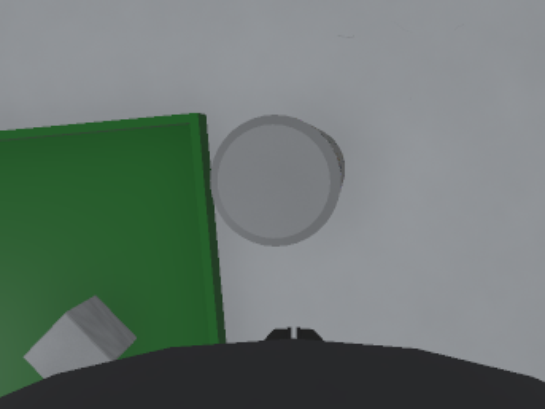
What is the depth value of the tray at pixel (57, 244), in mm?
375 millimeters.

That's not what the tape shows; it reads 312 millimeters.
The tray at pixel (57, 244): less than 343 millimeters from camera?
Yes.

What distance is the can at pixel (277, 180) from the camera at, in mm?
180 millimeters.

